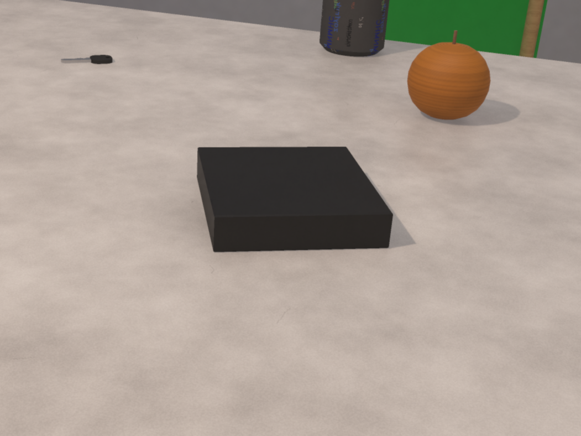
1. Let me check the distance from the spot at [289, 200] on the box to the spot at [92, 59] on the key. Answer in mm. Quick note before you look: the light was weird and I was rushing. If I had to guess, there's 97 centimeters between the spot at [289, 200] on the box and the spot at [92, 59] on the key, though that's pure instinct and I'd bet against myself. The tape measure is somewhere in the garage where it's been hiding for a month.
374
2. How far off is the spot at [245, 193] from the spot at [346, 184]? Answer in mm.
60
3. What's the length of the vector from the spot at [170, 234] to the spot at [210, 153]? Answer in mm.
75
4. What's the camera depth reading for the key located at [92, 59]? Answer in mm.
756
